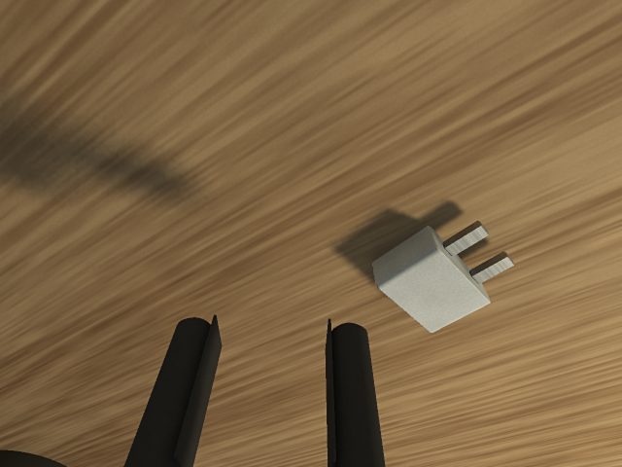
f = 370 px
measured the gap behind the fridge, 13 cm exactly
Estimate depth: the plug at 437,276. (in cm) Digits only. 15.5
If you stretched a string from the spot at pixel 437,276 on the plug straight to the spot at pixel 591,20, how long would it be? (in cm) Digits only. 10
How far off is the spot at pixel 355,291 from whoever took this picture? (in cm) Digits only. 18.6
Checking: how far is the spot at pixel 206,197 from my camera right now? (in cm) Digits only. 15.6
